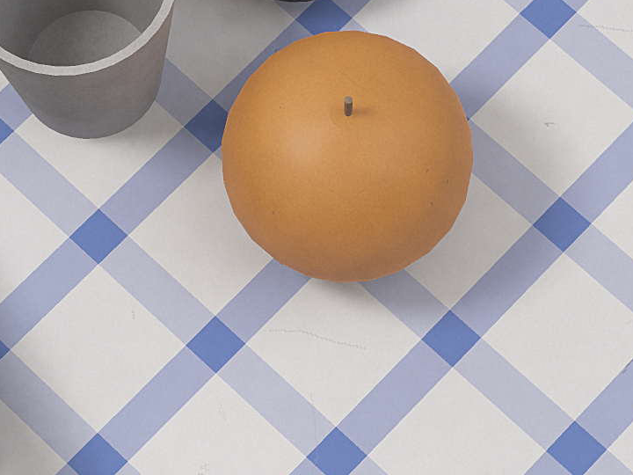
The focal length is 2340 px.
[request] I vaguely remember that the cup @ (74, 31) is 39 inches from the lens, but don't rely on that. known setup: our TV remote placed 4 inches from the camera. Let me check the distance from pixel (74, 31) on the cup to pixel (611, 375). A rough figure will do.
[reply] about 9 inches
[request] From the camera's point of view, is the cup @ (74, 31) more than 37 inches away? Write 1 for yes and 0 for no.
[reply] 0
